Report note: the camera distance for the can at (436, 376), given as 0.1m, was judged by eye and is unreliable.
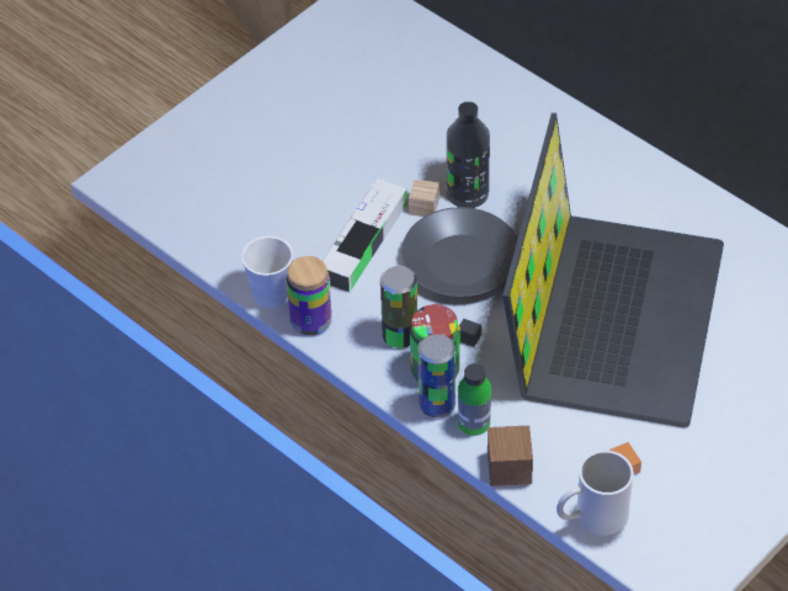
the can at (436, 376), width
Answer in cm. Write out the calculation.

Distance from the camera ≈ 315.4 cm
Edge pixels: (419, 376), (454, 376)
Size in pixels = 454 - 419 = 35 px
Focal length ≈ 2250 px
Actual size = distance from the camera × size in pixels / focal length = 315.4 × 35 / 2250 = 4.9 cm
